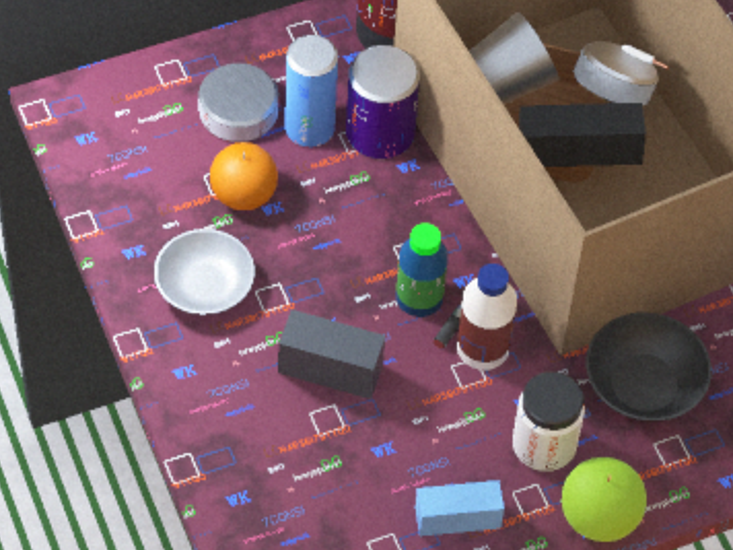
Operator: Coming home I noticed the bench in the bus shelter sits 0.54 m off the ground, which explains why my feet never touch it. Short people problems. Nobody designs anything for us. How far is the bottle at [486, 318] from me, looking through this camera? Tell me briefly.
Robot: Maybe 2.62 m.
